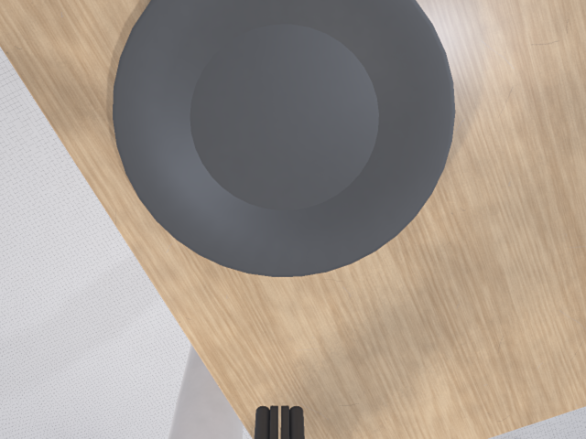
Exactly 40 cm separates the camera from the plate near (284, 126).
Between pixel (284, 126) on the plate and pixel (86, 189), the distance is 113.2 cm.
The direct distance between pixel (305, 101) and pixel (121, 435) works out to 165.4 cm.
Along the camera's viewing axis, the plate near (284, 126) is 40 cm out.
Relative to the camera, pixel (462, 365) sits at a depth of 49.7 cm.
